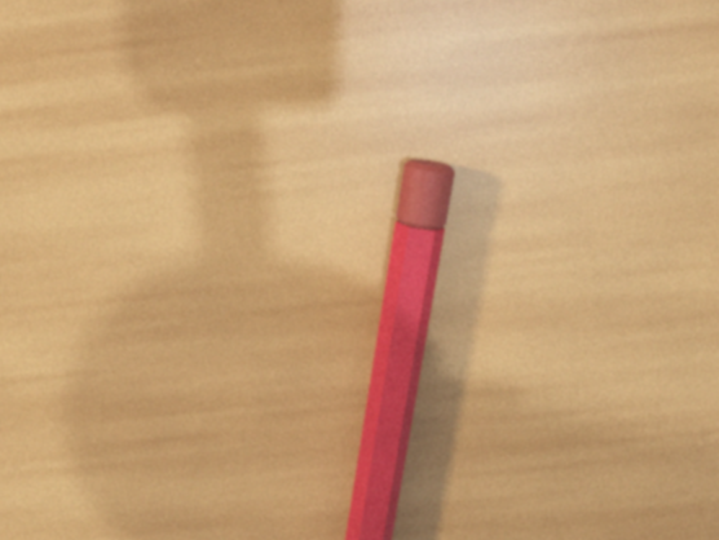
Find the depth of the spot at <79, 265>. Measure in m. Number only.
0.174
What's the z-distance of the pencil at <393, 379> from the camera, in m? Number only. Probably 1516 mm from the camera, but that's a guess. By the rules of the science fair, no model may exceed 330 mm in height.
0.171
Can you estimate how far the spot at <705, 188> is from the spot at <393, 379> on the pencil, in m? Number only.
0.076
